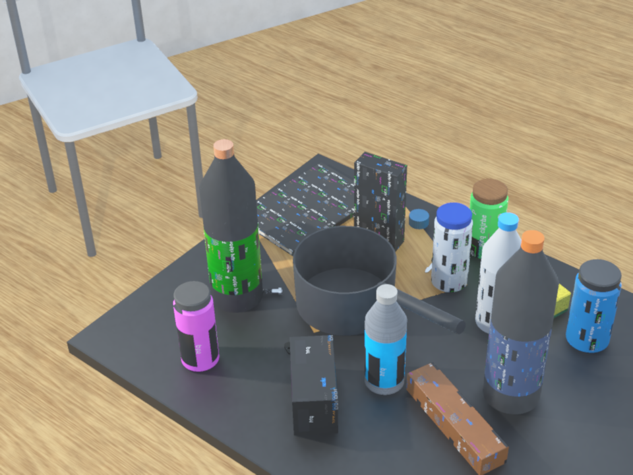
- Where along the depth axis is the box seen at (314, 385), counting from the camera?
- I'd estimate 5.2 feet.
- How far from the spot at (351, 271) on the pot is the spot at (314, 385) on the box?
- 1.1 feet
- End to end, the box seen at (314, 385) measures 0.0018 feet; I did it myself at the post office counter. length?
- About 0.5 feet, going by the photo. Is 0.0018 feet a typo?
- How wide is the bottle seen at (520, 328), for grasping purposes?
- Approximately 0.3 feet.
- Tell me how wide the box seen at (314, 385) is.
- My estimate is 0.2 feet.
